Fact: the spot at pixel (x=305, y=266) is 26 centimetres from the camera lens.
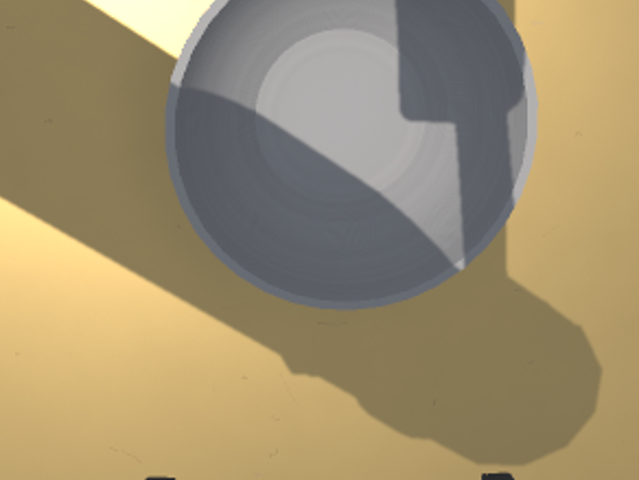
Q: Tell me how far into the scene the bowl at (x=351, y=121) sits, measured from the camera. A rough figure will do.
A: 27 centimetres.
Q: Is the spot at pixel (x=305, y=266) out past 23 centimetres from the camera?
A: Yes.
